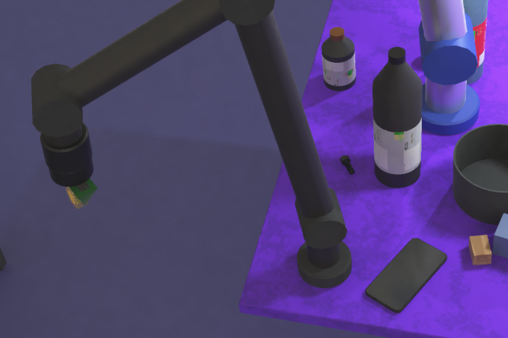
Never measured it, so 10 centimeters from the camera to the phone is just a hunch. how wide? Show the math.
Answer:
Depth ≈ 189.9 cm
Endpoints: (391, 261), (421, 288)
Size in the image = √((421 − 391)² + (288 − 261)²) = 40 px
Focal length ≈ 1070 px
Actual size = depth × size in the image / focal length = 189.9 × 40 / 1070 = 7.1 cm
